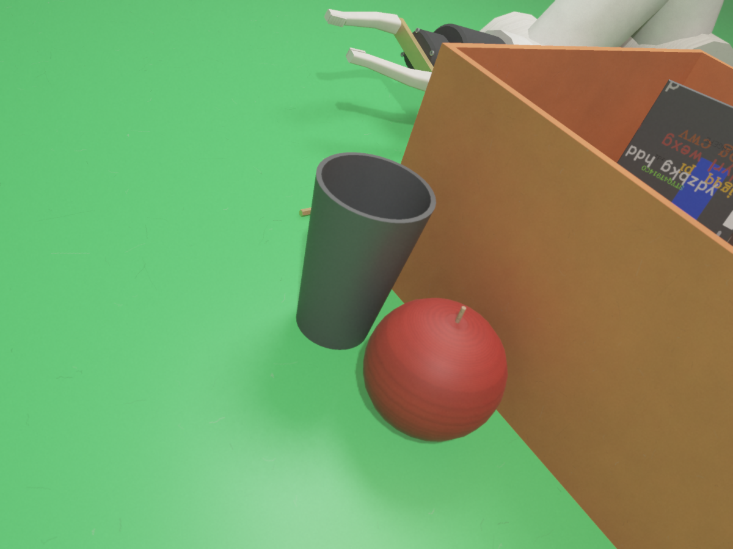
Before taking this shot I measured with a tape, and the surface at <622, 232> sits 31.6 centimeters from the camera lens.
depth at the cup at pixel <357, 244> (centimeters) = 35
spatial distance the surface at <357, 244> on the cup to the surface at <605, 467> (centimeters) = 17.8
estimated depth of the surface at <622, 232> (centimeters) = 31.6
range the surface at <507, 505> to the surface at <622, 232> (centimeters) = 15.9
